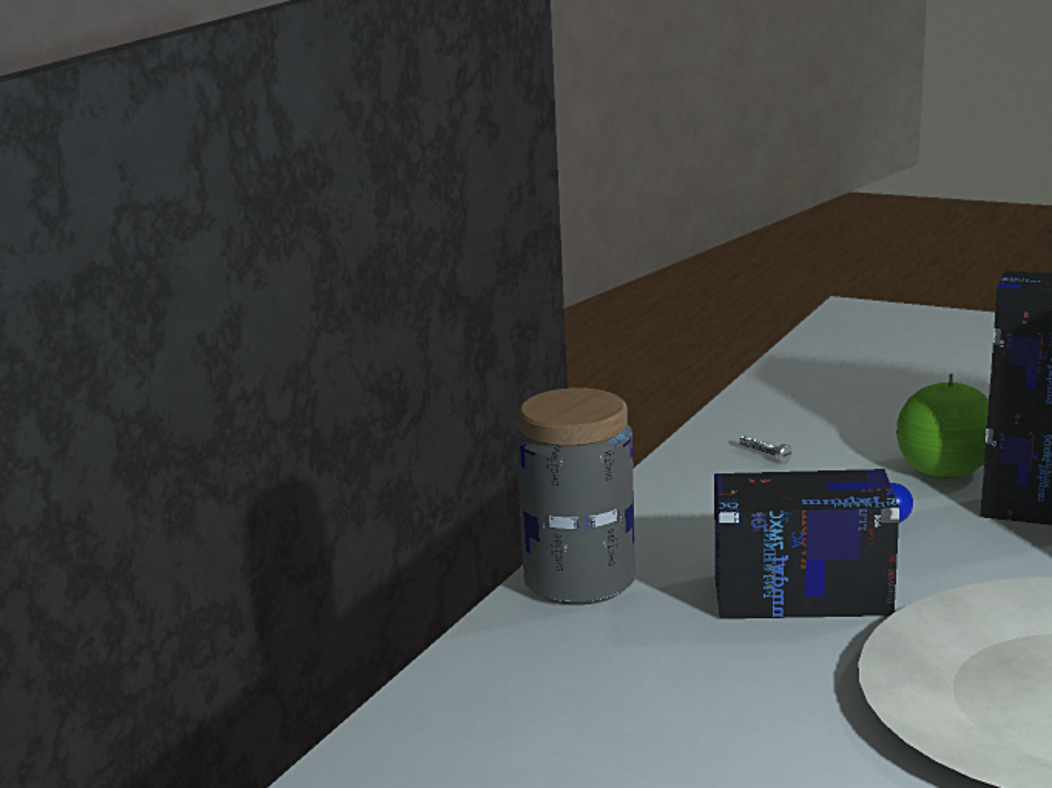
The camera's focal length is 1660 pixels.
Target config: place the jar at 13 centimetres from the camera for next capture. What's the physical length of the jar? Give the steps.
Depth ≈ 111.1 cm
Opposite edges: (572, 388), (579, 603)
Span in pixels = √((579 - 572)² + (603 - 388)²) = 215 px
Real span = depth · span in pixels / focal length = 111.1 · 215 / 1660 = 14.4 cm
